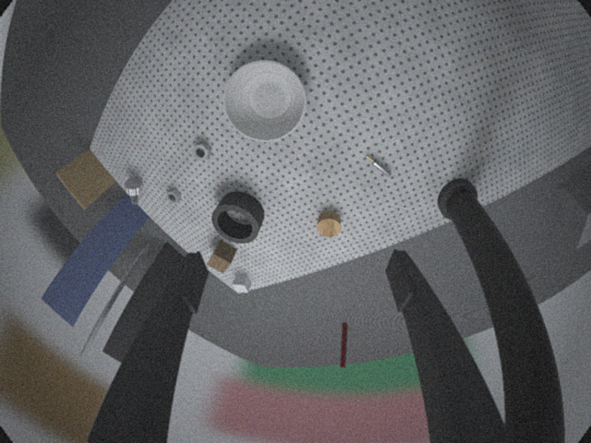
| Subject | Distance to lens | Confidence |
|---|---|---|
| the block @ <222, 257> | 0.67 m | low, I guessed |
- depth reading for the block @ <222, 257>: 0.516 m
